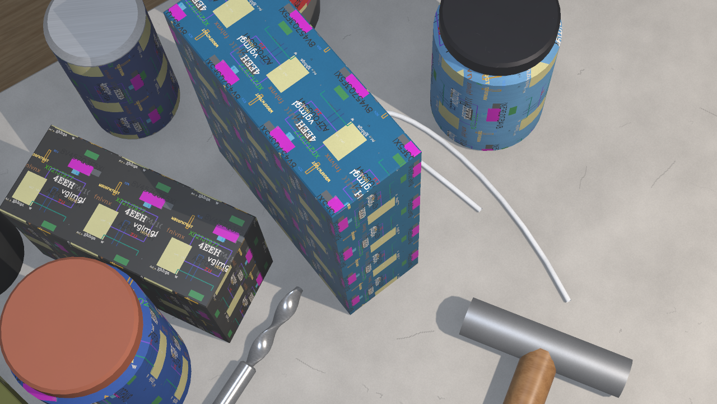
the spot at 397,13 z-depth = 825 millimetres
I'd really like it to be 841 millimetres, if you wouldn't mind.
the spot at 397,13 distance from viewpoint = 825 millimetres
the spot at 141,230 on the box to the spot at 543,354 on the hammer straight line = 267 millimetres
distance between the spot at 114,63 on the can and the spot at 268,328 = 200 millimetres
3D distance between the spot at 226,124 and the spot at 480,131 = 181 millimetres
